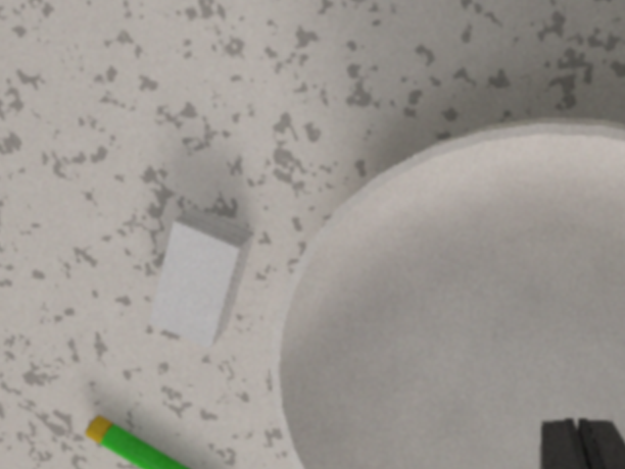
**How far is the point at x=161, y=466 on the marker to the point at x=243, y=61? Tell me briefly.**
Looks like 19.9 cm.

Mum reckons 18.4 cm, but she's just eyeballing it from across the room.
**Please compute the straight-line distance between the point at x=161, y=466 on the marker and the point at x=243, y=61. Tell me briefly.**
About 19.9 cm.

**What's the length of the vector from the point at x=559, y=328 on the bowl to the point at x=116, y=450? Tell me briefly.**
It comes to 22 cm.

